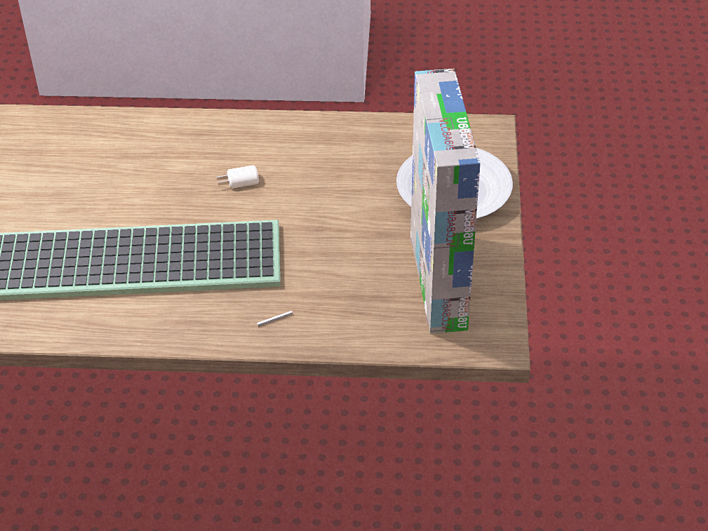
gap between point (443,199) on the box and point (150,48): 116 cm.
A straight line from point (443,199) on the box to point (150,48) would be 116 cm long.
